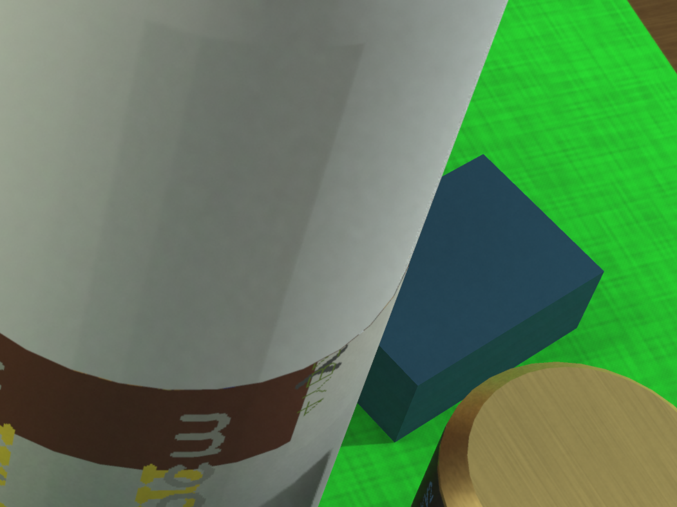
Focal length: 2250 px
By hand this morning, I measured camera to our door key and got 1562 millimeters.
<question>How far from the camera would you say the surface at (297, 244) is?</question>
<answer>Around 329 millimeters.</answer>
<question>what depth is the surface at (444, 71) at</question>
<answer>I'd estimate 316 millimeters.</answer>
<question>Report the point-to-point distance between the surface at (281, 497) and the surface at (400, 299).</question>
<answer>Around 156 millimeters, point to point.</answer>
